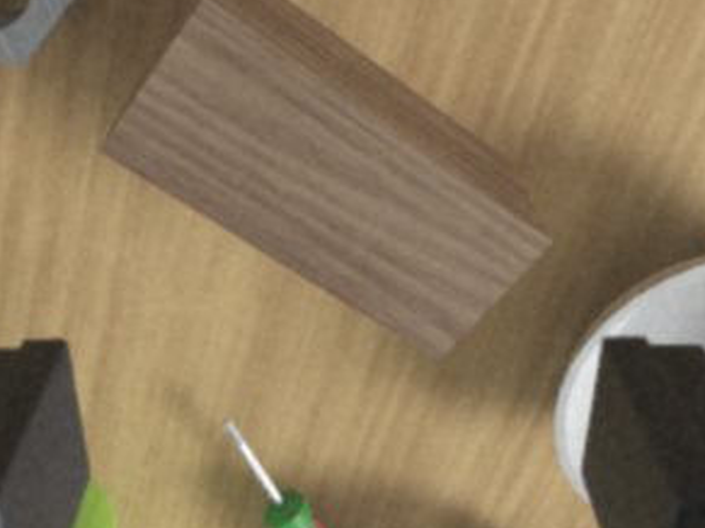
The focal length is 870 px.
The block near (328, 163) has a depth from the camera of 192 mm.
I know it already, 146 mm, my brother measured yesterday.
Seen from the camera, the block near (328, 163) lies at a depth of 146 mm.
